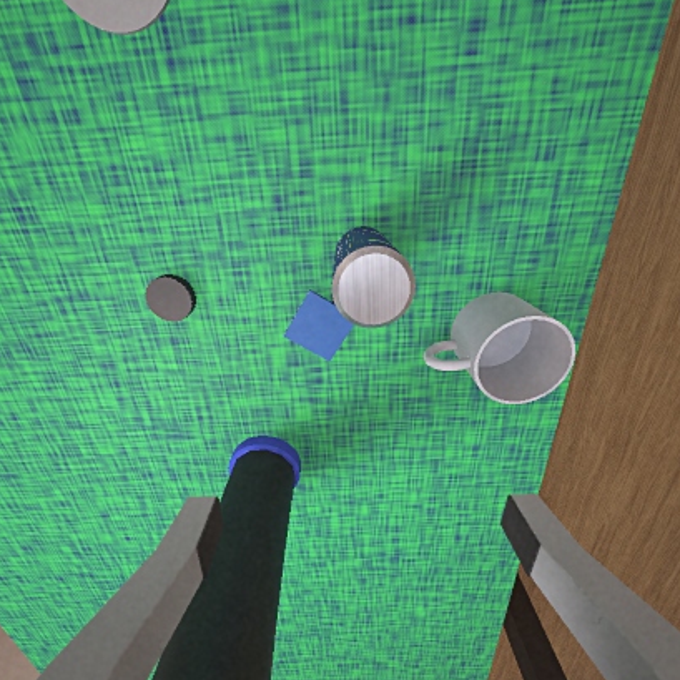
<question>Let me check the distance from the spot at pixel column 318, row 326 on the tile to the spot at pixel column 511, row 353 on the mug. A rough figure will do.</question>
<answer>0.21 metres</answer>
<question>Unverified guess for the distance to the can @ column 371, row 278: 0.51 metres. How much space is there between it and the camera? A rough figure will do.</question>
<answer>0.22 metres</answer>
